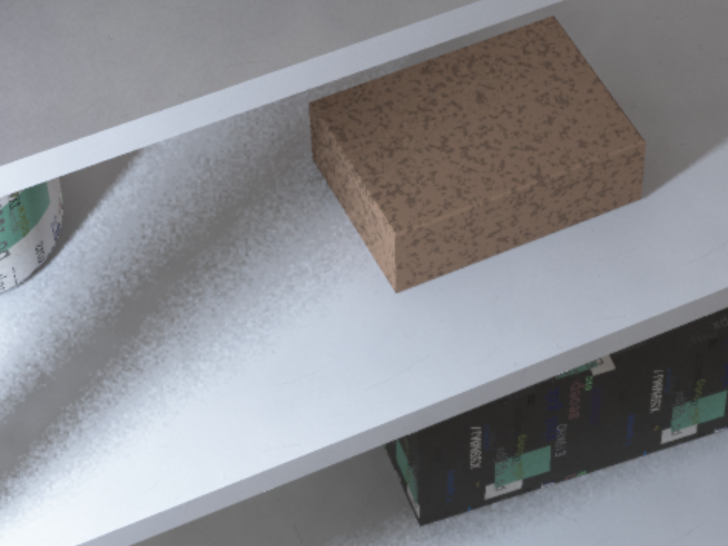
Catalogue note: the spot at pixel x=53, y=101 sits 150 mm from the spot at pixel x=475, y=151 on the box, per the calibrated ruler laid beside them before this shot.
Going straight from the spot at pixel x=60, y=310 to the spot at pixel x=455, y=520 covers 154 mm.
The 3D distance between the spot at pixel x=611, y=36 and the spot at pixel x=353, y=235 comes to 91 mm.
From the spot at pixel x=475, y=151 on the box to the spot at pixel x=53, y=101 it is 150 mm.
